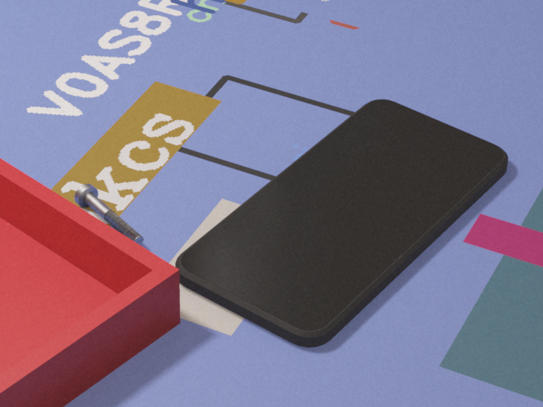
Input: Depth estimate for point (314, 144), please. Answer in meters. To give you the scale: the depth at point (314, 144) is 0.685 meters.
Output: 0.685 meters
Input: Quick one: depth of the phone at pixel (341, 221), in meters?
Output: 0.643 meters
